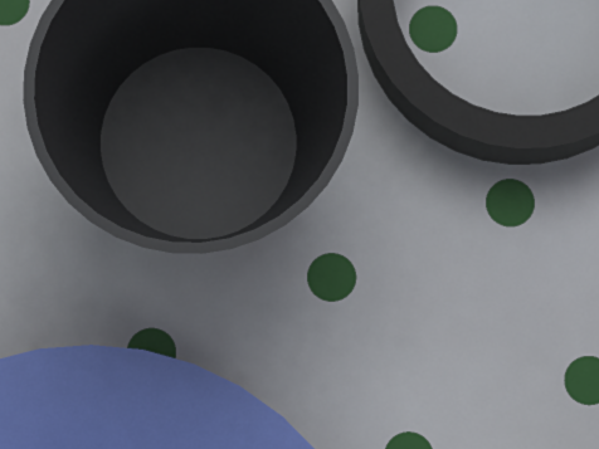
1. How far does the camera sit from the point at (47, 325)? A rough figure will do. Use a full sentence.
The camera is separated from the point at (47, 325) by 35 inches.
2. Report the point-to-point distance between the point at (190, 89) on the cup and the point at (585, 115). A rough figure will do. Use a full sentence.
From the point at (190, 89) on the cup to the point at (585, 115) it is 5 inches.
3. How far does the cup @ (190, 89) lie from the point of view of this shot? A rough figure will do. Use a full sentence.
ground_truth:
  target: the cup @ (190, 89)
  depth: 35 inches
The camera sees the cup @ (190, 89) at a depth of 35 inches.
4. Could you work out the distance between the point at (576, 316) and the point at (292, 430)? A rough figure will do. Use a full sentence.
The 3D distance between the point at (576, 316) and the point at (292, 430) comes to 4 inches.
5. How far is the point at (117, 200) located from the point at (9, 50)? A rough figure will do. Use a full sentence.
As the crow flies, the point at (117, 200) to the point at (9, 50) is 2 inches.
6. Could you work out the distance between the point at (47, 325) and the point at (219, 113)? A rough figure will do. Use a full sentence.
Measured in 3D, the distance from the point at (47, 325) to the point at (219, 113) is 3 inches.
